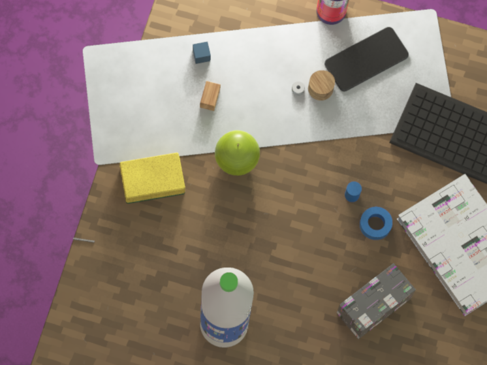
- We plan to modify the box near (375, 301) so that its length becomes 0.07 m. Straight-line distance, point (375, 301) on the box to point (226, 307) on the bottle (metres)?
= 0.34
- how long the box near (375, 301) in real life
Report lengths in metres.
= 0.14
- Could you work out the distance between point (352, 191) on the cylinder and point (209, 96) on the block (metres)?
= 0.33
